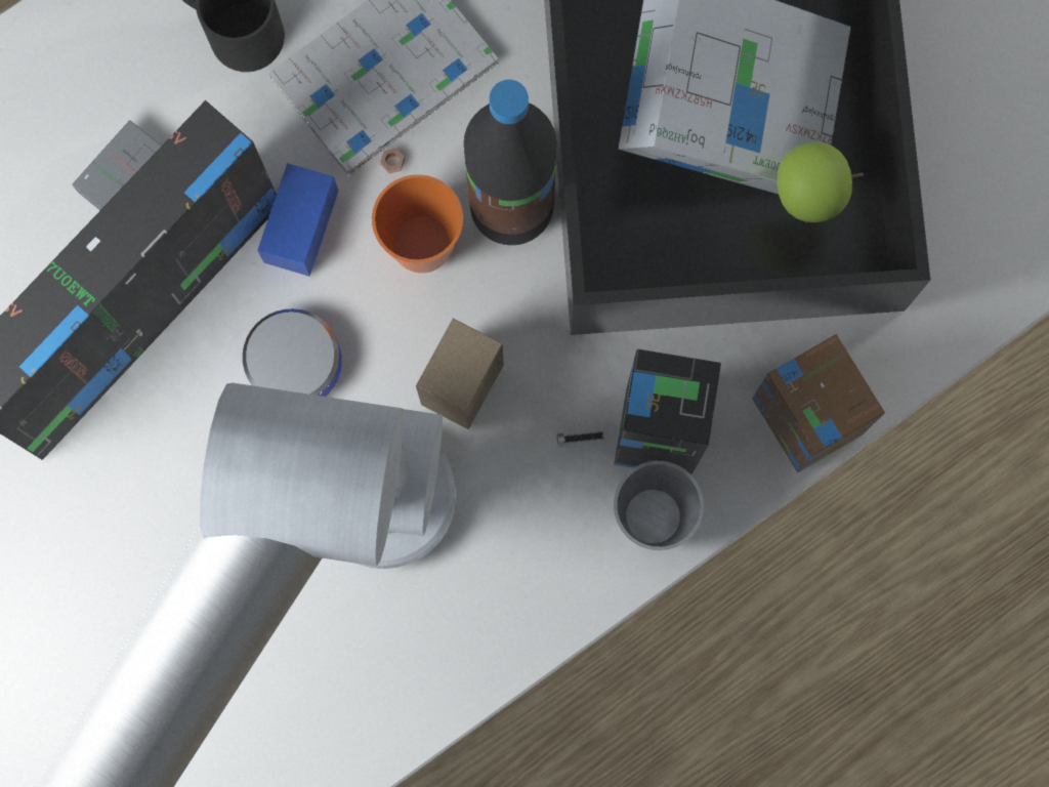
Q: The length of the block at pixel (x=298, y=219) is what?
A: 9 centimetres
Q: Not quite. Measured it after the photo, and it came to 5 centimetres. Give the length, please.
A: 5 centimetres
